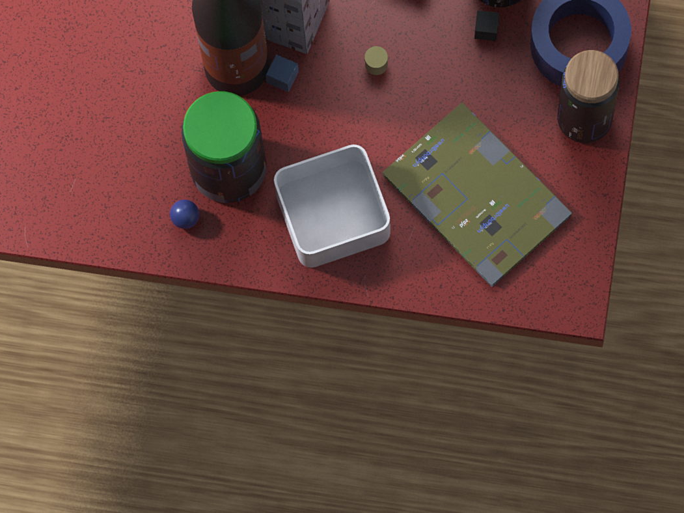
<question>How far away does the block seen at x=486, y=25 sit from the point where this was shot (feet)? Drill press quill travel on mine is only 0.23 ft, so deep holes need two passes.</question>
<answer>10.8 ft, roughly.</answer>
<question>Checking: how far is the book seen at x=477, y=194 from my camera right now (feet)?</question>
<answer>10.7 ft, roughly.</answer>
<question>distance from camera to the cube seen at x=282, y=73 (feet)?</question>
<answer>I'd estimate 10.8 ft.</answer>
